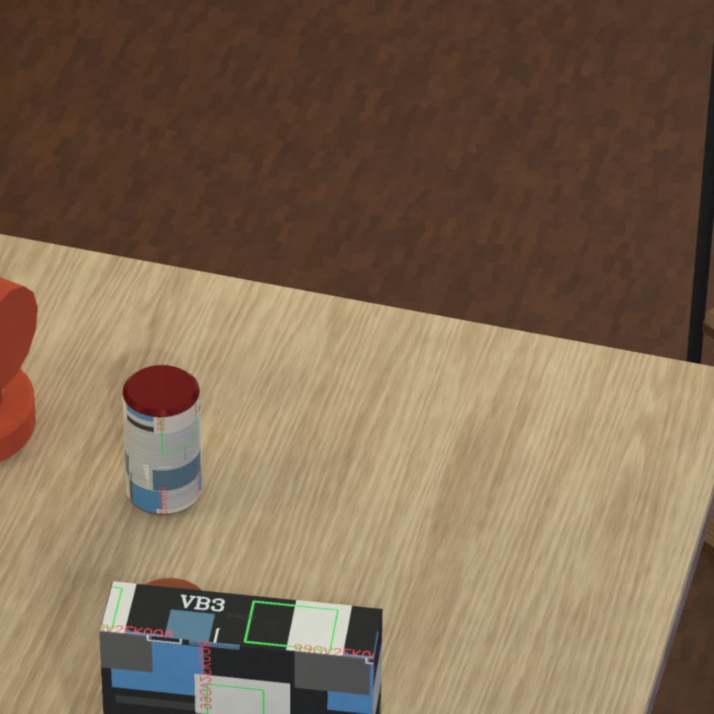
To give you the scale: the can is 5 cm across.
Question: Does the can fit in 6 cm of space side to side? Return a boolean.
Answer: true

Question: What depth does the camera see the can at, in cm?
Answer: 259 cm

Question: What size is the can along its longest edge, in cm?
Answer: 10 cm

